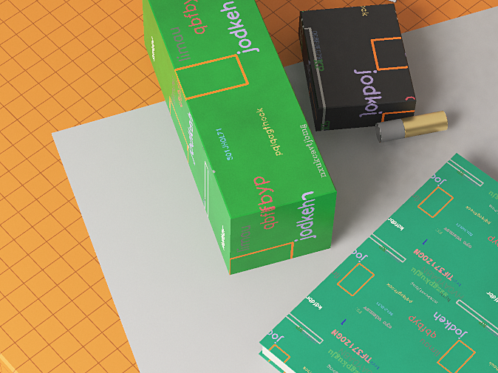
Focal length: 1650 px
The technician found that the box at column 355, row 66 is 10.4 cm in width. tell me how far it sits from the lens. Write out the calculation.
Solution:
Physical span = 10.4 cm (as stated)
Endpoints: (305, 74), (405, 56)
Span in the image = sqrt((405 - 305)^2 + (74 - 56)^2) = 102 px
Depth = focal length * physical span / span in the image = 1650 * 10.4 / 102 = 168.2 cm
